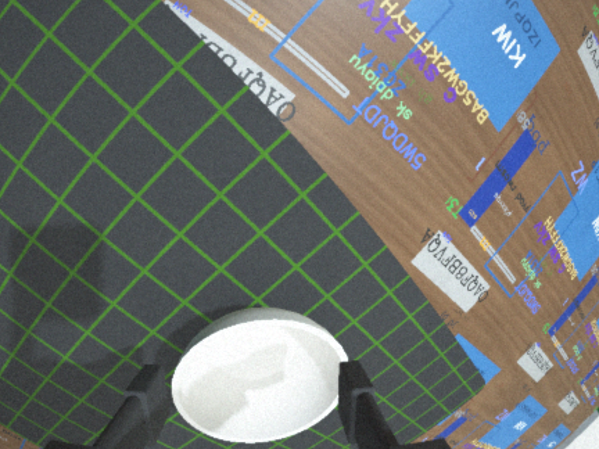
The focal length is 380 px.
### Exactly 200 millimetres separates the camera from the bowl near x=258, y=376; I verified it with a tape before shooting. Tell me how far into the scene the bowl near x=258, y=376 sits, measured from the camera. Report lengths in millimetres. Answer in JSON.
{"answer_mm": 200}

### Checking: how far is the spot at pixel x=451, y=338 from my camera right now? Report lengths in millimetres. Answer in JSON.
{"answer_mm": 231}

